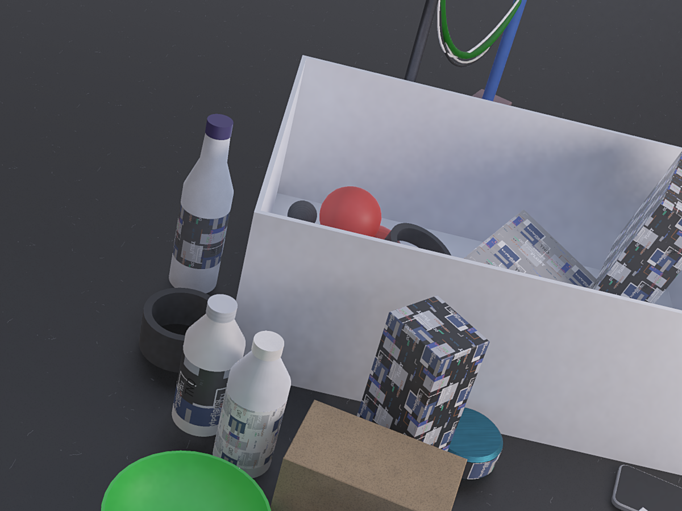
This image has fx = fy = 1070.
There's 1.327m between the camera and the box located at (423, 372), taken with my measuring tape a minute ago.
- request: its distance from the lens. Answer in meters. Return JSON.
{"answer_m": 1.327}
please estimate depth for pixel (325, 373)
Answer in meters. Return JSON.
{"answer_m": 1.548}
